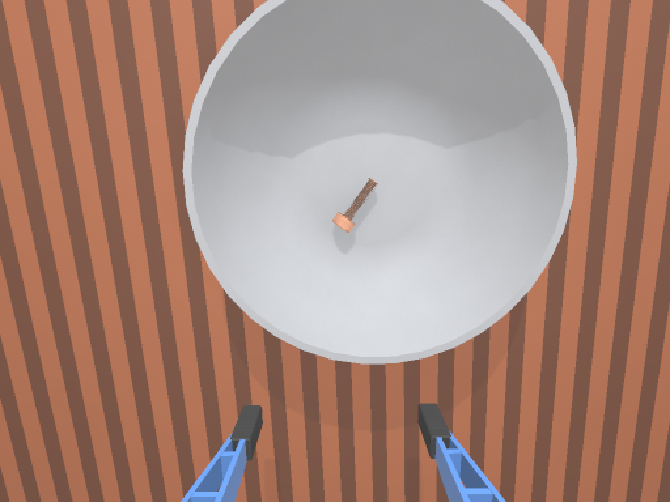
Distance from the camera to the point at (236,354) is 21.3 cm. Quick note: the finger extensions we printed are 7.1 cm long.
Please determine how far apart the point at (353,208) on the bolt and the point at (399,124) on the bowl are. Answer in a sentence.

The distance from the point at (353,208) on the bolt to the point at (399,124) on the bowl is 5.1 cm.

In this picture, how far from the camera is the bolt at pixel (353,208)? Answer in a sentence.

The z-distance from the camera to the bolt at pixel (353,208) is 18.3 cm.

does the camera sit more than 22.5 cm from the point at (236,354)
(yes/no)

no

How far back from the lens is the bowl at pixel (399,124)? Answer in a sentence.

The depth at the bowl at pixel (399,124) is 18.2 cm.

